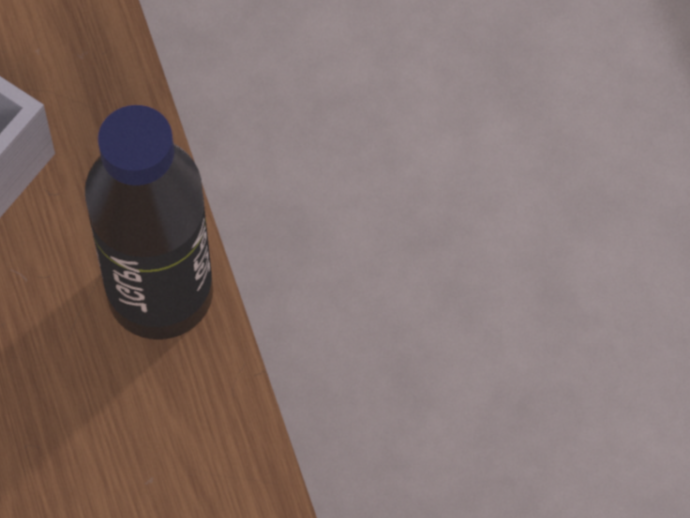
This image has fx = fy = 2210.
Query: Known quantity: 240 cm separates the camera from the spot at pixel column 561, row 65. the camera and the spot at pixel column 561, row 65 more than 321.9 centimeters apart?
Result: no
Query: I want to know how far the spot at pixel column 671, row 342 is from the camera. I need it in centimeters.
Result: roughly 226.3 centimeters
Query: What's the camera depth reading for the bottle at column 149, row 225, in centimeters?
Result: roughly 105.2 centimeters
